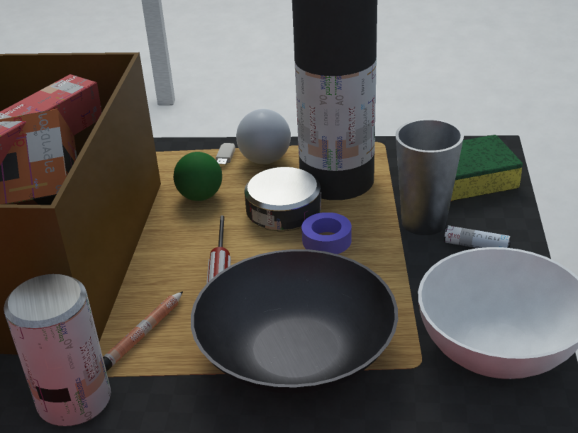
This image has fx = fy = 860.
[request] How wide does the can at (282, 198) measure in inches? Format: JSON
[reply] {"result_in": 3.2}
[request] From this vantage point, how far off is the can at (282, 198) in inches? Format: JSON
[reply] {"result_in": 36.6}
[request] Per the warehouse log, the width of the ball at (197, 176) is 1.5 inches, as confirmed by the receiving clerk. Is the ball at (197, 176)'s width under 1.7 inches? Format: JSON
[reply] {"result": true}
